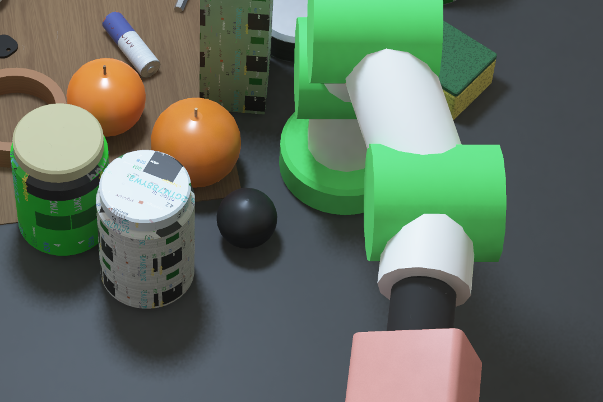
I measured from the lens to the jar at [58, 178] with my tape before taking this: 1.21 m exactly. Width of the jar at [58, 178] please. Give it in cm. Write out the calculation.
Depth = 121.0 cm (from the question)
Edge pixels: (14, 185), (101, 174)
Span in the image = sqrt((101 - 14)^2 + (185 - 174)^2) = 88 px
Focal length: about 1930 px
Actual span = depth * span in the image / focal length = 121.0 * 88 / 1930 = 5.5 cm
